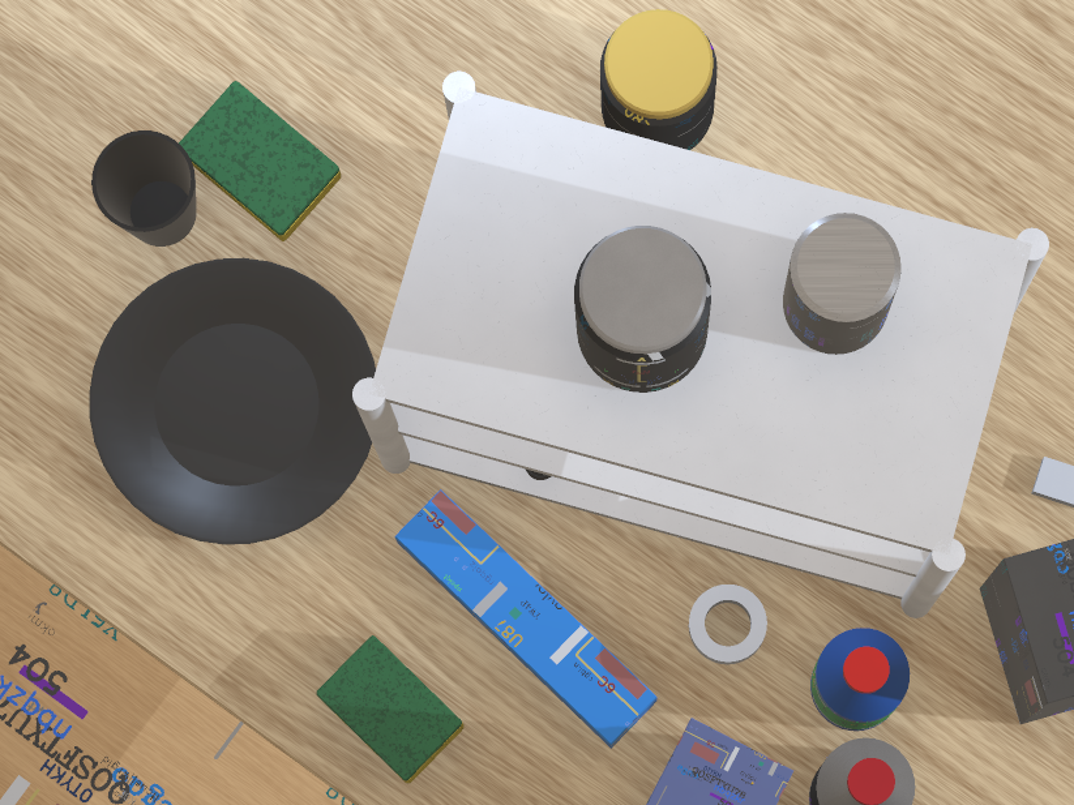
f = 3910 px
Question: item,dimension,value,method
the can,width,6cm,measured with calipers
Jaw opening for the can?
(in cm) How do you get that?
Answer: Physical size ≈ 6.0 cm, as given
No estimate is needed, so the answer is 6.0 cm.
